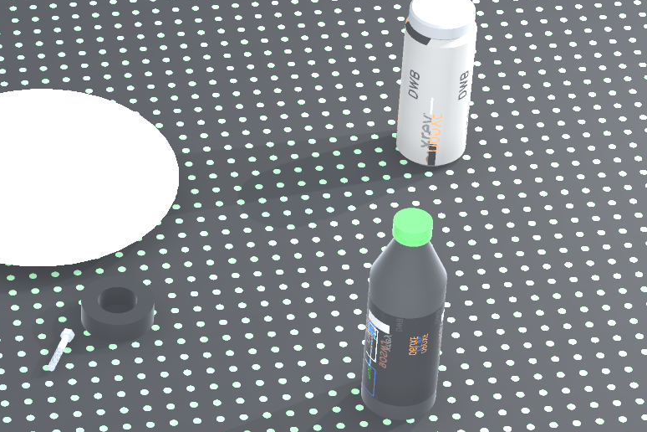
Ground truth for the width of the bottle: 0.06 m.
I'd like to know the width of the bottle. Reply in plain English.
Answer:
It's 0.06 m, as stated.
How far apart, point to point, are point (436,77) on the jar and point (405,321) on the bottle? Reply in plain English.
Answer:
Straight line: 0.32 m.
